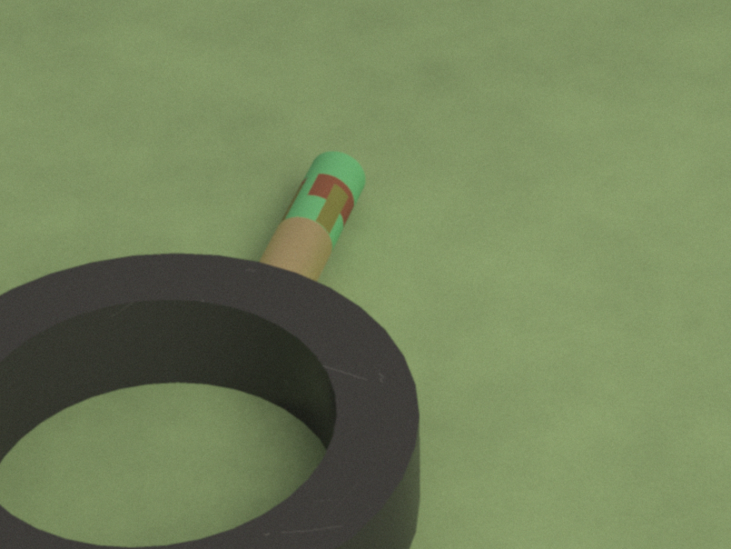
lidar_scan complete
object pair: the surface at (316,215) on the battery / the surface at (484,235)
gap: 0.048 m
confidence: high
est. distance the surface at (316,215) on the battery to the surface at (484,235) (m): 0.048
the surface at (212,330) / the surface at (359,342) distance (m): 0.04
